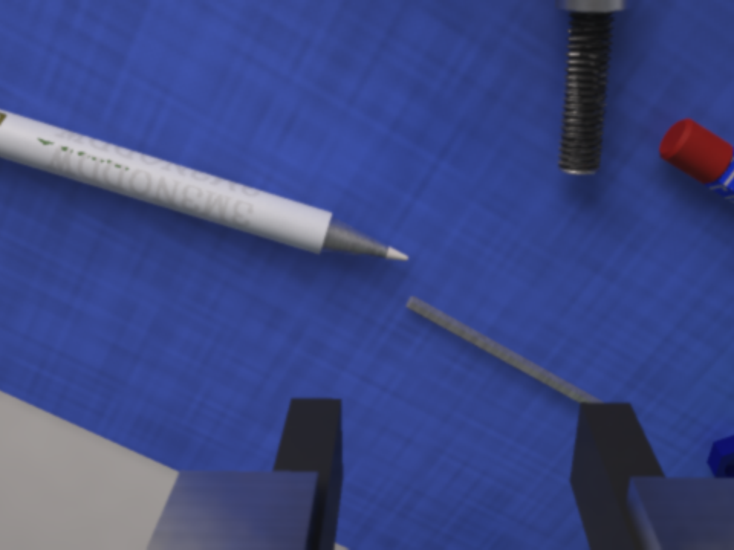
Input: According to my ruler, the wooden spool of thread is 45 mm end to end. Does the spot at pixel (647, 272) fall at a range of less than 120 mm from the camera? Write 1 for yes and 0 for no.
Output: 0
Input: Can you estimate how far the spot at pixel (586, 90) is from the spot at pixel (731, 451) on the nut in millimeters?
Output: 111
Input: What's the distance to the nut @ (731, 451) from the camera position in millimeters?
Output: 198
